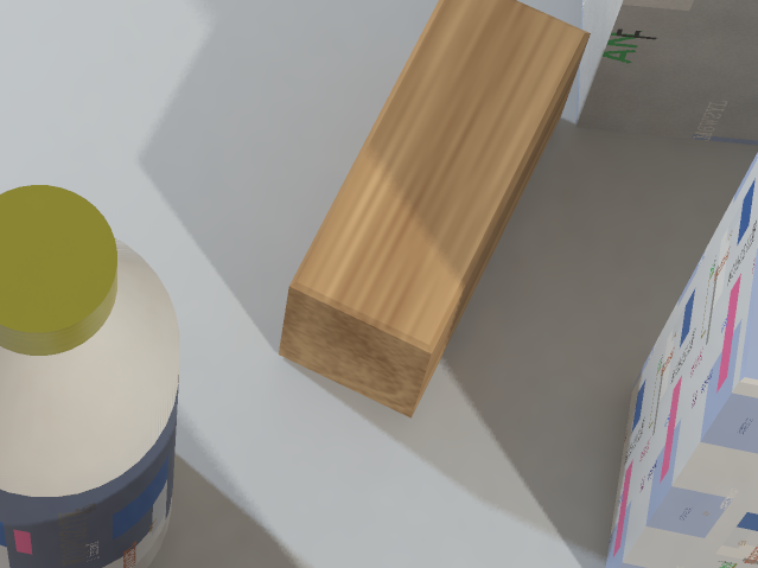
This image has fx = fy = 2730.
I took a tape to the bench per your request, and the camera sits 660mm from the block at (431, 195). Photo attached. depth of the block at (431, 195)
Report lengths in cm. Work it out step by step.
Distance ≈ 66.0 cm, as given
There's nothing to calculate: the depth is 66.0 cm.
